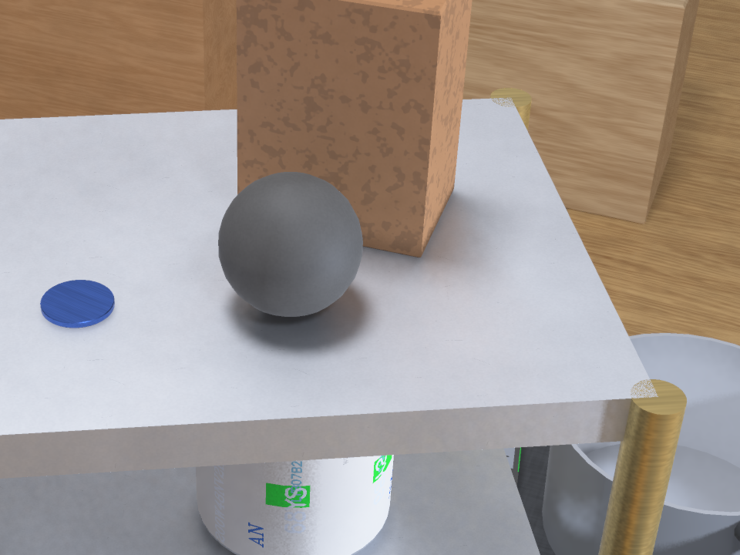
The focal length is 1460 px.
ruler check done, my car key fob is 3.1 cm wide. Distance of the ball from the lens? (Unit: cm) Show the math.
True size ~ 4.2 cm
Opposite edges: (218, 244), (362, 244)
Size in the image = 362 - 218 = 144 px
Depth = focal length * true size / size in the image = 1460 * 4.2 / 144 = 42.6 cm
